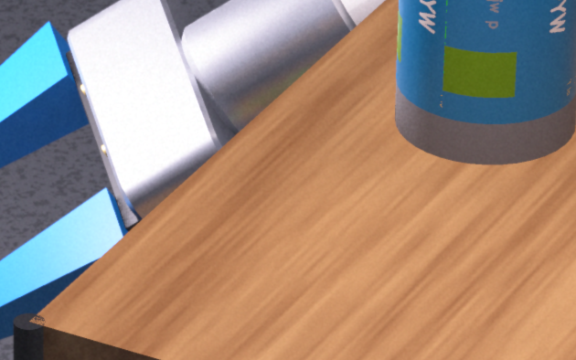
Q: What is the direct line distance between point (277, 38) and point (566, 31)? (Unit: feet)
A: around 0.8 feet
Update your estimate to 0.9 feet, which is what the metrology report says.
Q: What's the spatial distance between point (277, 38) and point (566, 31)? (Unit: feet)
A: 0.9 feet
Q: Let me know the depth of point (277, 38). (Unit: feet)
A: around 6.9 feet
